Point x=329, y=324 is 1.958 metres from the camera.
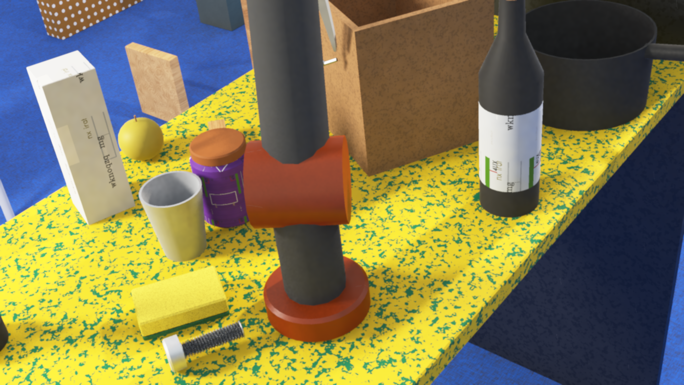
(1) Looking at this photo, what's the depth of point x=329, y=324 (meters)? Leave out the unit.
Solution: 1.958
